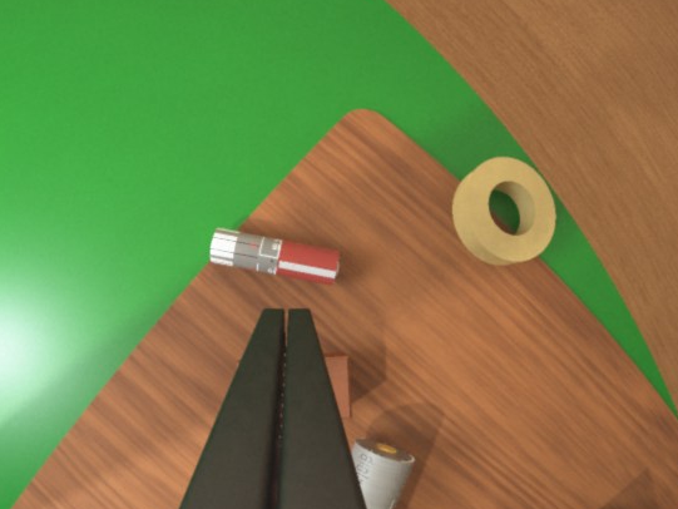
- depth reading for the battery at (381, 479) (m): 0.187
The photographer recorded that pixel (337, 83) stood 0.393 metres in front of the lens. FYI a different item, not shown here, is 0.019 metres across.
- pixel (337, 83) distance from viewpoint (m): 0.393
